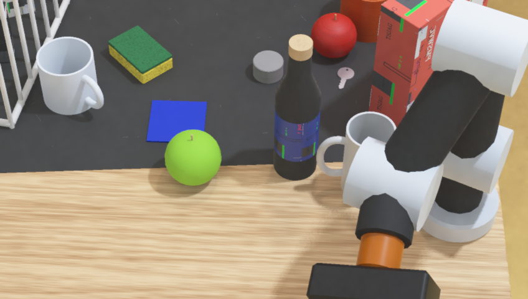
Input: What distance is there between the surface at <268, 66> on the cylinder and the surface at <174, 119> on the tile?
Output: ~16cm
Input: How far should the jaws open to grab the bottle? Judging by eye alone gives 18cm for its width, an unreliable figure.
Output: ~6cm
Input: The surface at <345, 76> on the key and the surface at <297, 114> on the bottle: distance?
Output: ~25cm
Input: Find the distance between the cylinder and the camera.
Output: ~165cm
